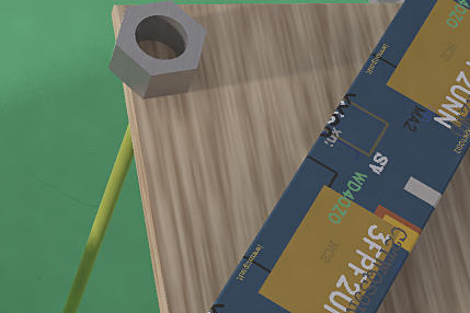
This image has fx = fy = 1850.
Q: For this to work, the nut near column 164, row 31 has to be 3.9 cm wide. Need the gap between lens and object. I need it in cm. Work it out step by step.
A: Real size ≈ 3.2 cm
Endpoints: (117, 38), (199, 61)
Apparent size = √((199 - 117)² + (61 - 38)²) = 85 px
Distance = focal length × real size / apparent size = 1850 × 3.2 / 85 = 69.6 cm
